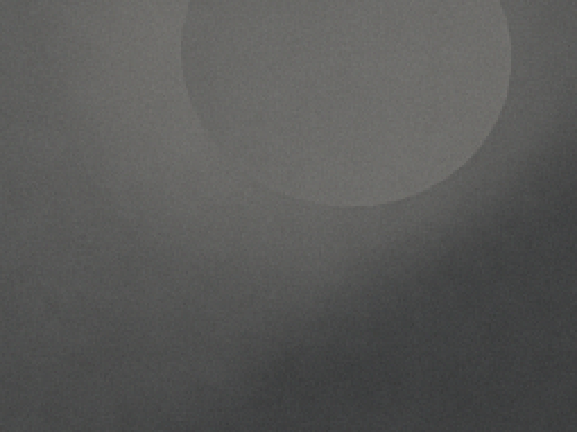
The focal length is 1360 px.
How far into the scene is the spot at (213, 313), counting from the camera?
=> 0.345m.
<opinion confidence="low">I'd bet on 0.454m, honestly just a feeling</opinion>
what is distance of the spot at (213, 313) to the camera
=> 0.345m.
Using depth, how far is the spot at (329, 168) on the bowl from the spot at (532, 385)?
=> 0.074m.
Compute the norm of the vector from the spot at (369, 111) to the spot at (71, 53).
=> 0.072m.
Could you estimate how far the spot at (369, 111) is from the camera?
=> 0.332m.
